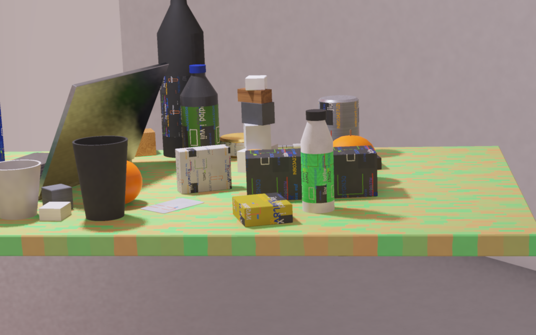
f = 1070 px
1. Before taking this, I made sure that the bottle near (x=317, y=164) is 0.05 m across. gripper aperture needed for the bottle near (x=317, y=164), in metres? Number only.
0.05
